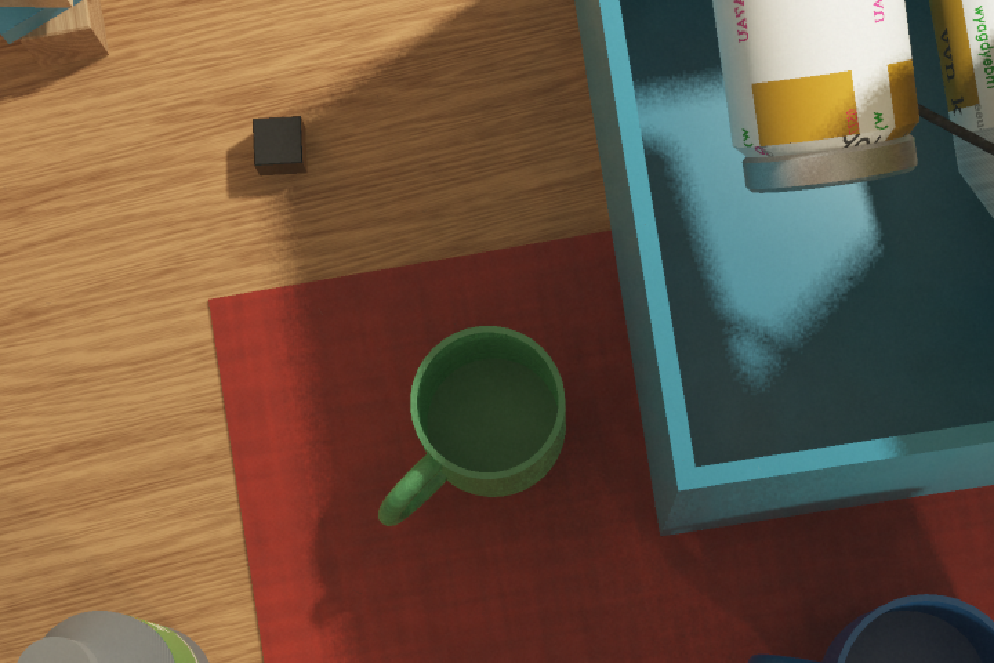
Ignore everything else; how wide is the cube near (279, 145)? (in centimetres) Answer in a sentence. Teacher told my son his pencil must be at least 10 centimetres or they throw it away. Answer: Width-wise, the cube near (279, 145) comes in at 2.5 centimeters.
